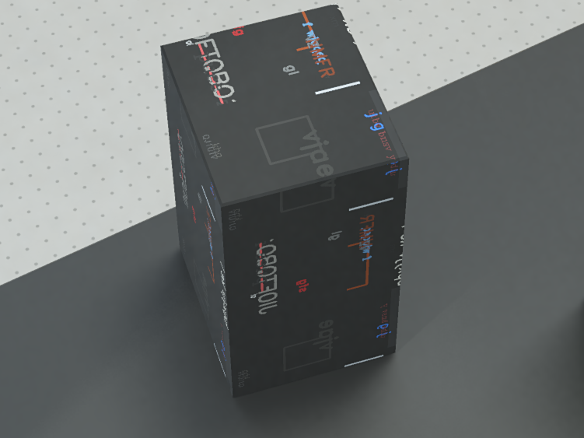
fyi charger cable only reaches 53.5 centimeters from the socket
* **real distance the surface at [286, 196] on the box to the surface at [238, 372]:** 10.4 centimeters.
